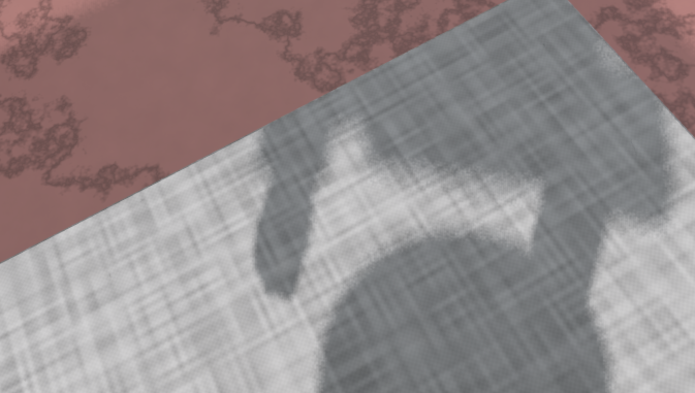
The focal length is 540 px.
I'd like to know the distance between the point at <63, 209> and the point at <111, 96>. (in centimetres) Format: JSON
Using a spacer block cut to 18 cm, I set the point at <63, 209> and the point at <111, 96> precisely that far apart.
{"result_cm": 18}

